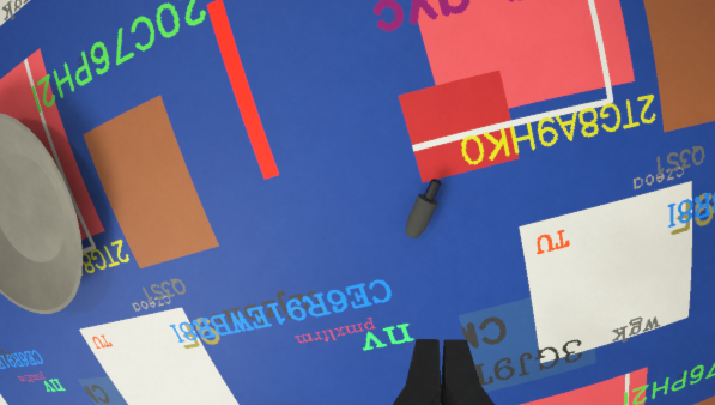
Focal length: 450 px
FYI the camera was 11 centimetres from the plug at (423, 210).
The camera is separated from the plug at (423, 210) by 11 centimetres.
